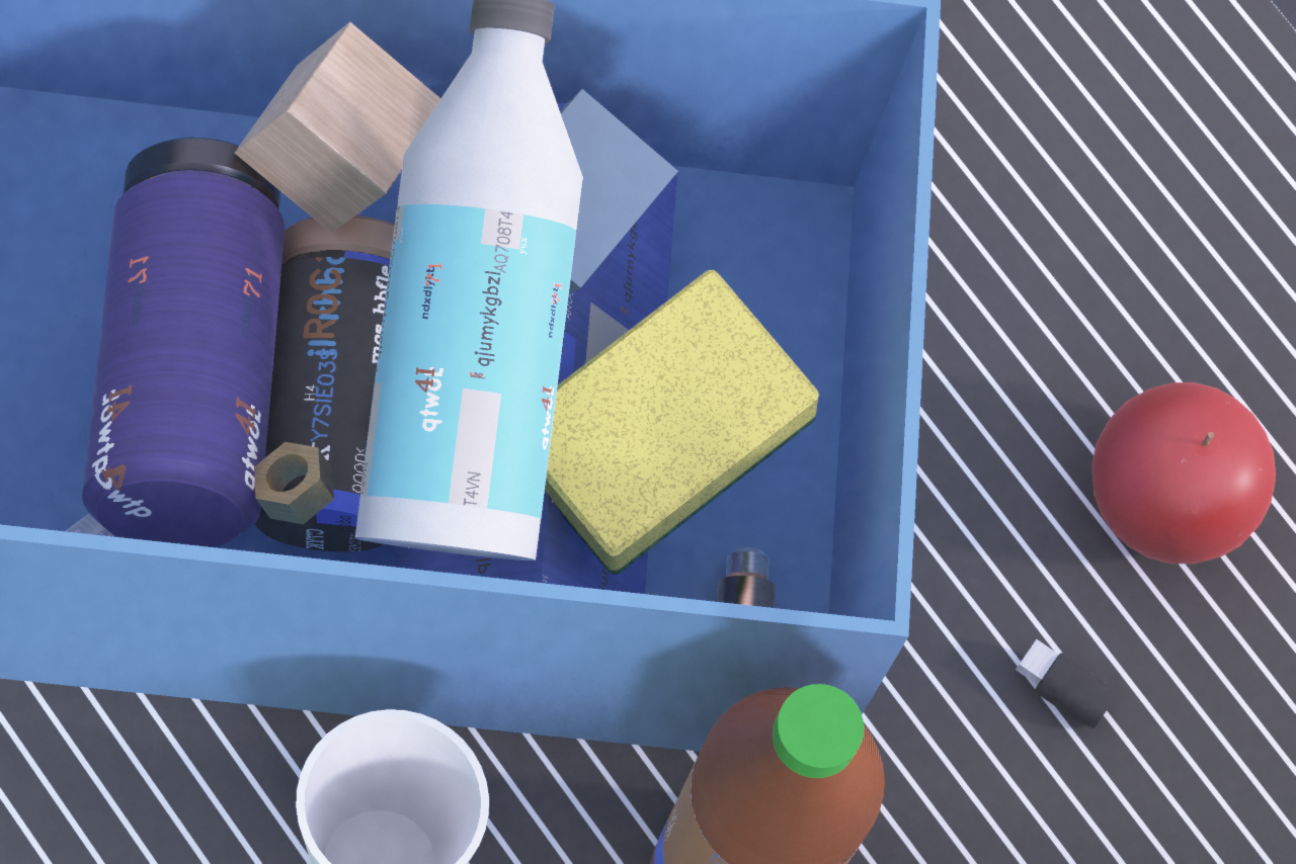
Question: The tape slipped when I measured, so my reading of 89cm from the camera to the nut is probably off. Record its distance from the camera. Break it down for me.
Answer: Physical size ≈ 2.9 cm
Edge pixels: (263, 508), (324, 458)
Size in the image = √((324 - 263)² + (508 - 458)²) = 79 px
Focal length ≈ 3830 px
Distance from the camera = focal length × physical size / size in the image = 3830 × 2.9 / 79 = 140.6 cm
